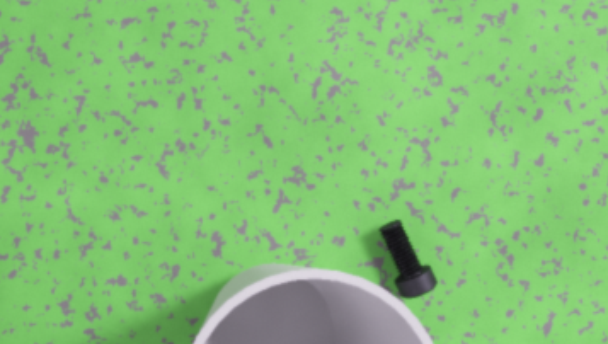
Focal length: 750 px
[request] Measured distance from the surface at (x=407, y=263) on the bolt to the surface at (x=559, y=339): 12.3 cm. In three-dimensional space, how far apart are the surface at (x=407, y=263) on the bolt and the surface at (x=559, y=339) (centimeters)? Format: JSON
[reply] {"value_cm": 12.3}
